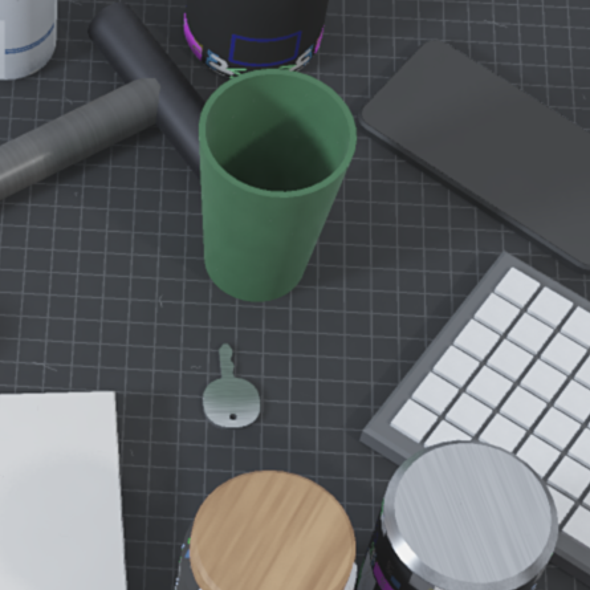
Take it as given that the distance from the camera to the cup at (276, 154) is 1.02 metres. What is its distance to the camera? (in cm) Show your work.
Distance from the camera ≈ 102.0 cm (your figure)
So the depth is 102.0 cm.
